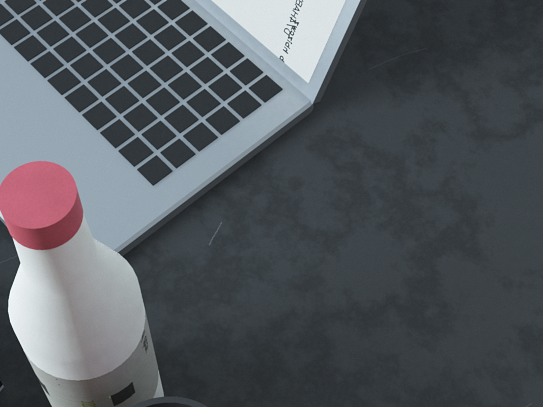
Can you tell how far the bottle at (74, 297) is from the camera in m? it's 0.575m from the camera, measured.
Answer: 0.575
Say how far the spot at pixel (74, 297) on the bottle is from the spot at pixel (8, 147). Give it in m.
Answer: 0.34
